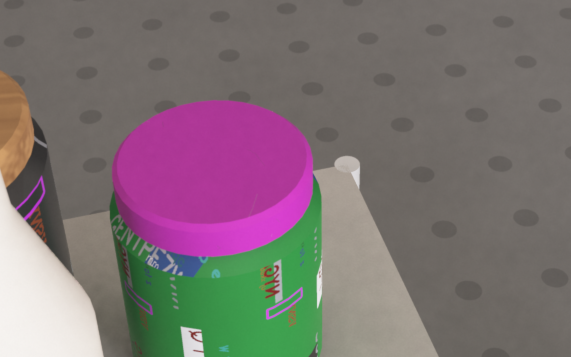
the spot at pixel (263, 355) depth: 42.4 centimetres
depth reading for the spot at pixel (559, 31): 101.5 centimetres
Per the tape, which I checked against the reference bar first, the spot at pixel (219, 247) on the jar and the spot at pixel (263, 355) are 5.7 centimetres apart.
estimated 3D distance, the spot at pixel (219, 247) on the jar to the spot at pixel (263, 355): 5.7 centimetres
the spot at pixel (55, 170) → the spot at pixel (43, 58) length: 15 centimetres
